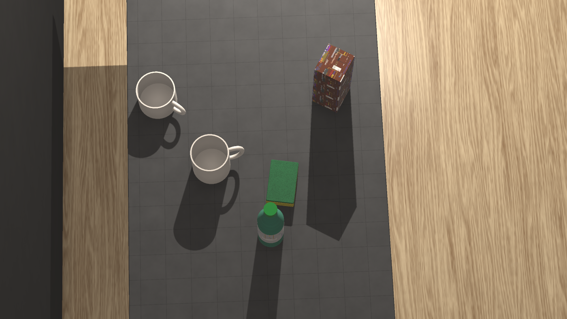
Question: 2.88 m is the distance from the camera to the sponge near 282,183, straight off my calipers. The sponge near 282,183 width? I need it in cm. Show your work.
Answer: Distance = 288.0 cm (from the question)
Edge pixels: (268, 181), (296, 184)
Size in pixels = √((296 - 268)² + (184 - 181)²) = 28 px
Focal length ≈ 1400 px
True size = distance × size in pixels / focal length = 288.0 × 28 / 1400 = 5.8 cm
